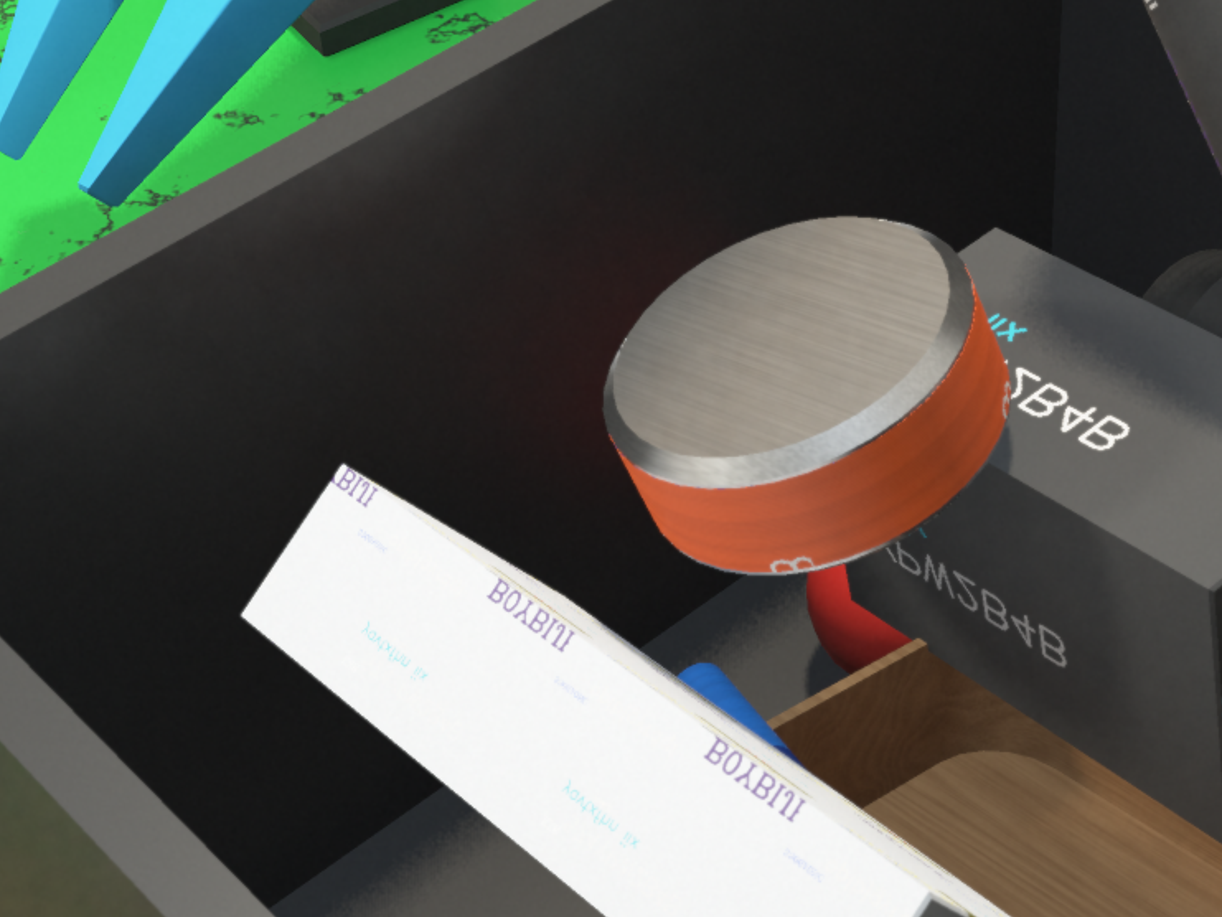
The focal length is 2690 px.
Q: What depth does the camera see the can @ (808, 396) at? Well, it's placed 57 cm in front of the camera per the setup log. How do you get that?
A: Depth ≈ 57.0 cm, as given
So the depth is 57.0 cm.
